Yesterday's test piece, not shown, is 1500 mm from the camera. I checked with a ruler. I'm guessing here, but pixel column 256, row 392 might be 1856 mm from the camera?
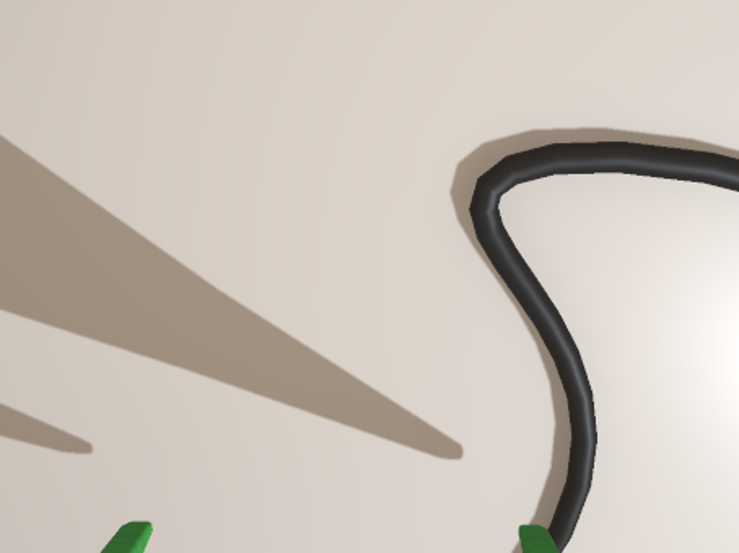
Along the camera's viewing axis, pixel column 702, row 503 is 159 mm out.
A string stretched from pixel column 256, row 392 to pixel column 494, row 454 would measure 59 mm.
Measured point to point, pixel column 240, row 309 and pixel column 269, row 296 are 7 mm apart.
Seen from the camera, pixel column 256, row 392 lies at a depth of 153 mm.
